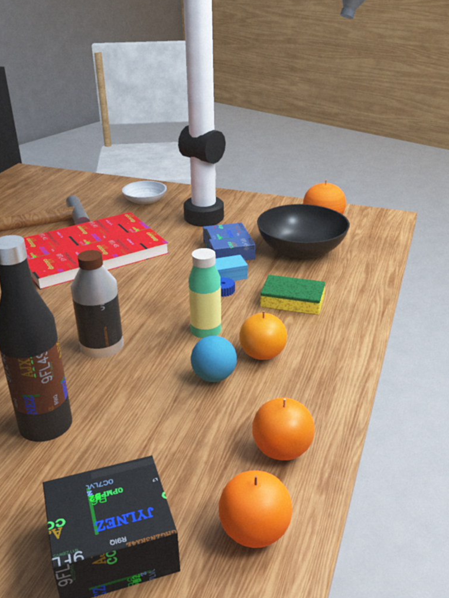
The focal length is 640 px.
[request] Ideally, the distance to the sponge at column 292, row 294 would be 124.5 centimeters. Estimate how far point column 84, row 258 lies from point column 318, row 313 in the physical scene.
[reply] approx. 34.2 centimeters
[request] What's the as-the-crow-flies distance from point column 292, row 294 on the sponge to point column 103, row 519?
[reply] approx. 46.2 centimeters
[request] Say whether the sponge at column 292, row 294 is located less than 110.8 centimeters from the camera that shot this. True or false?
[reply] true
